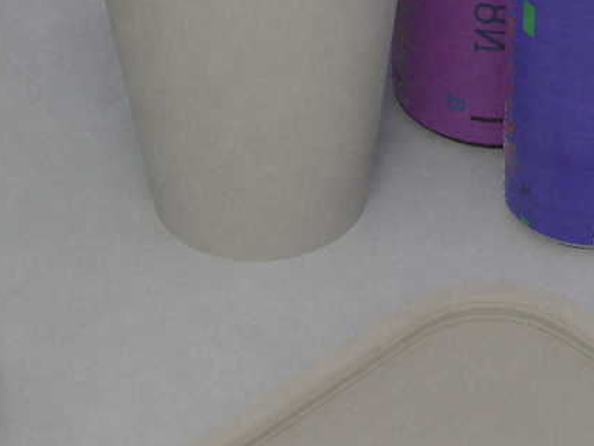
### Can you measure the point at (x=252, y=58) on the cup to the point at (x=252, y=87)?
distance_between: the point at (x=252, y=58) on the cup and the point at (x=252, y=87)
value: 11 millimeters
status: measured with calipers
11 millimeters

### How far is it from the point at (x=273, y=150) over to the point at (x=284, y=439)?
about 86 millimeters

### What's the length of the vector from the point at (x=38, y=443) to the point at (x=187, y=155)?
about 95 millimeters

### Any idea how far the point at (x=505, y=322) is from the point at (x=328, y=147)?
about 72 millimeters

